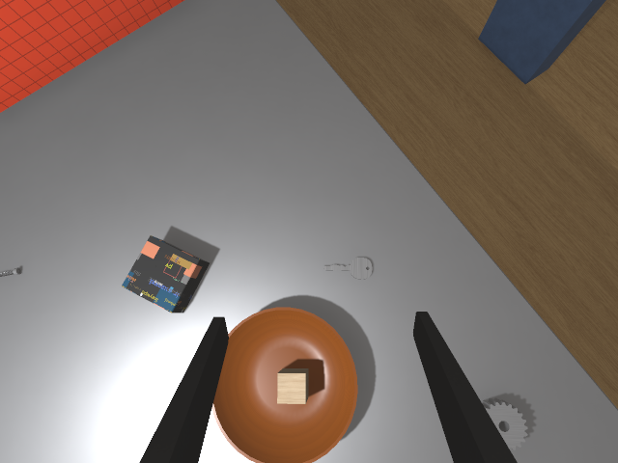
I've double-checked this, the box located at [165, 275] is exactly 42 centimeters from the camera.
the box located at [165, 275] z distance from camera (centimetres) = 42
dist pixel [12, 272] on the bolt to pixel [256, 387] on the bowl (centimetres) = 38
